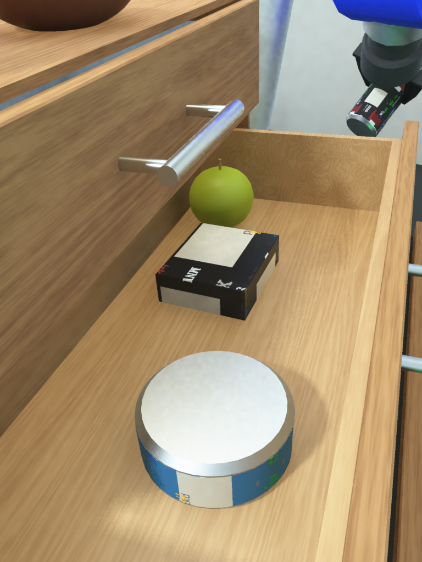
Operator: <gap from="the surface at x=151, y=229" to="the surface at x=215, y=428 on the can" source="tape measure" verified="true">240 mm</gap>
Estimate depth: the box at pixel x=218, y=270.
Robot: Depth: 387 mm.
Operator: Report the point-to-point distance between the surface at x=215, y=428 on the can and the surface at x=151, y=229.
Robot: 240 mm
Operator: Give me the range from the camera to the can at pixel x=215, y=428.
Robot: It's 256 mm away.
